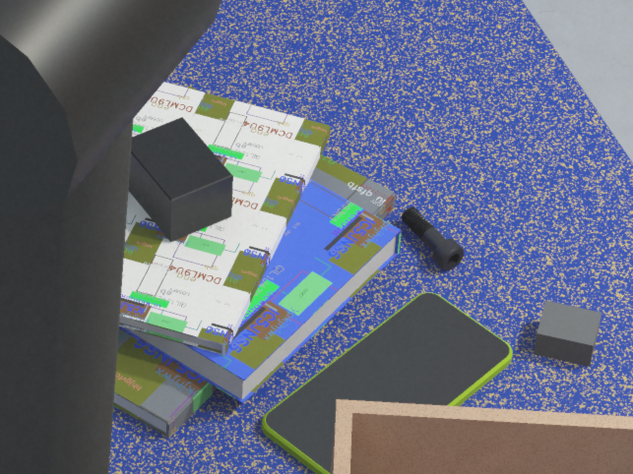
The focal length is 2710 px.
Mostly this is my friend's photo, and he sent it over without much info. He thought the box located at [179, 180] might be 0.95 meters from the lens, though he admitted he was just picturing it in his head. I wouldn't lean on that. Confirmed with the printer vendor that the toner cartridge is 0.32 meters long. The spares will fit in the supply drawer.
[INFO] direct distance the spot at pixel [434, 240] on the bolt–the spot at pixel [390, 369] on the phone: 0.11 meters
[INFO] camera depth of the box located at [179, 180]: 1.64 meters
